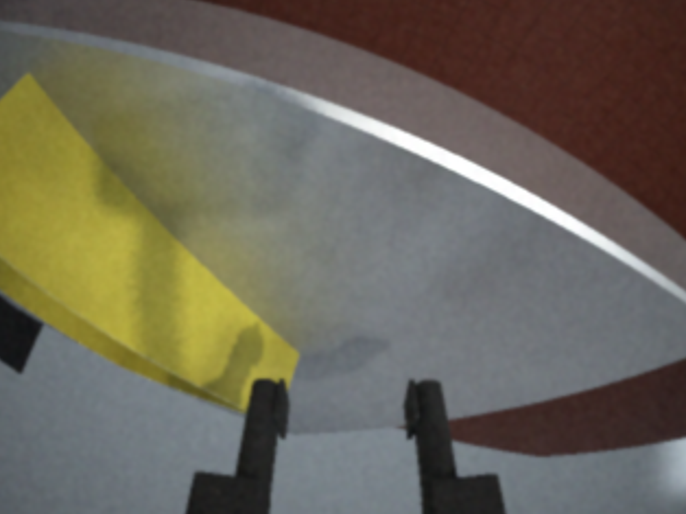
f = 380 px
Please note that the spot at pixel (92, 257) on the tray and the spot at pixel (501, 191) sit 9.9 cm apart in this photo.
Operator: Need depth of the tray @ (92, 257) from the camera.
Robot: roughly 8.8 cm
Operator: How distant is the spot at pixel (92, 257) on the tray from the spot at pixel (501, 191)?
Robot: 9.9 cm
